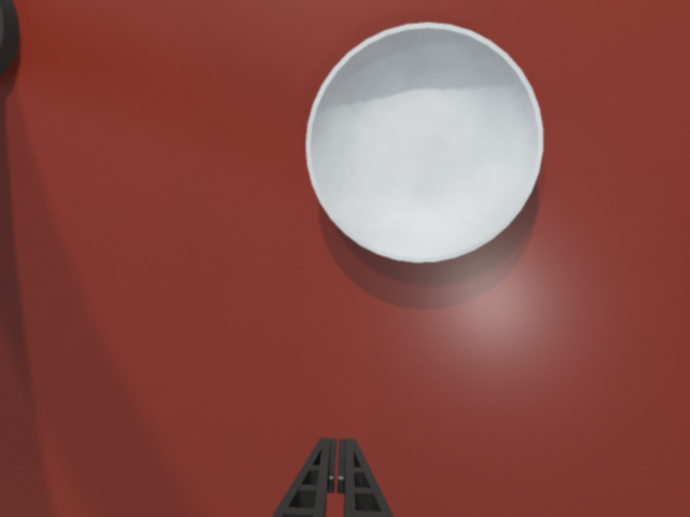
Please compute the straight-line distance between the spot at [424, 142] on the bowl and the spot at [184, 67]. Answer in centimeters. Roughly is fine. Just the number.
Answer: 18
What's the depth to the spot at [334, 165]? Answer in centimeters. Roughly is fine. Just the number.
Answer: 39
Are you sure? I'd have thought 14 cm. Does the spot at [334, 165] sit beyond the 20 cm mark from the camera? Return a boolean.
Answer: True
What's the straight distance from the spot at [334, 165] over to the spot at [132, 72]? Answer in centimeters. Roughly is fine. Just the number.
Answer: 17
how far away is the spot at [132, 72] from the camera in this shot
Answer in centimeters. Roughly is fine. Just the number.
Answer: 41
